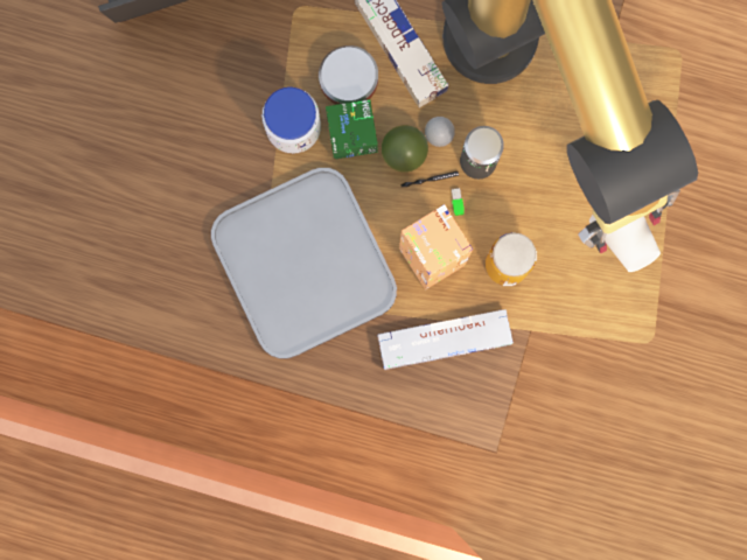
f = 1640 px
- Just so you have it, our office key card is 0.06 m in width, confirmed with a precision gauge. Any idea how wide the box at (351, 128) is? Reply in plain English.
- Around 0.06 m, I'd say.
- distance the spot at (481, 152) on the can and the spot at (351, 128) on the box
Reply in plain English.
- 0.19 m or so.
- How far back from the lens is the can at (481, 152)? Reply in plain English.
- Close to 2.21 m.
